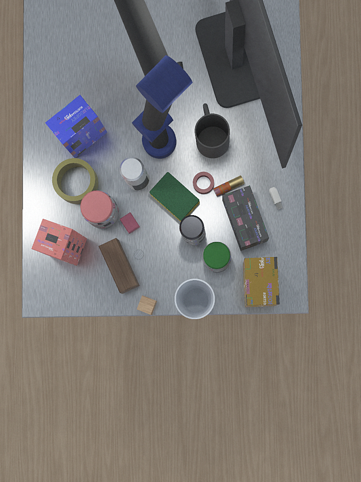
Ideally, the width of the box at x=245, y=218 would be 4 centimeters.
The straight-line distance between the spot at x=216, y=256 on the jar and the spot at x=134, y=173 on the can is 25 centimeters.
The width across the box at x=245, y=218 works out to 7 centimeters.
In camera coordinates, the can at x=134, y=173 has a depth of 178 centimeters.
